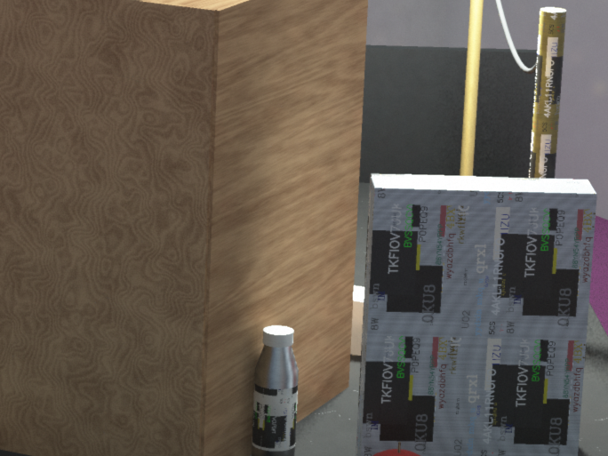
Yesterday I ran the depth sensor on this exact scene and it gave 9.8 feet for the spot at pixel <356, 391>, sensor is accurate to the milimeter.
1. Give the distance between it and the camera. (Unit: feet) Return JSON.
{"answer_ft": 9.8}
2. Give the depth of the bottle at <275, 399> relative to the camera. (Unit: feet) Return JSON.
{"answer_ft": 9}
